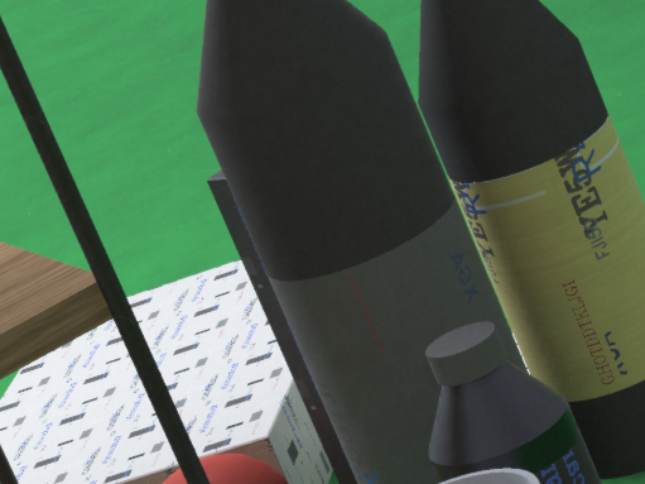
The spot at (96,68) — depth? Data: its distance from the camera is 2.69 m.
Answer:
It's 2.69 m.
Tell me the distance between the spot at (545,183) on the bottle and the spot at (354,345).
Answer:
I get 0.11 m.
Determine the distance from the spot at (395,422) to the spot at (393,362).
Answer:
It comes to 0.03 m.
